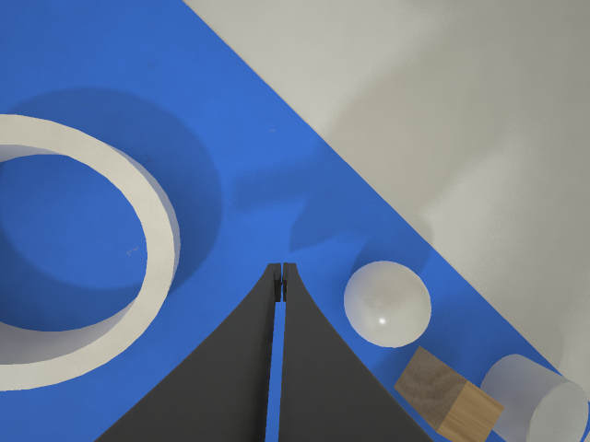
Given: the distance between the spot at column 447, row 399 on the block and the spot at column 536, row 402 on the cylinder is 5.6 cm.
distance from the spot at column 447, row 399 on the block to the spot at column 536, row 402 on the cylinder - 5.6 cm
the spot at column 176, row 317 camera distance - 10.2 cm
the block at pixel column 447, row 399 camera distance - 11.4 cm
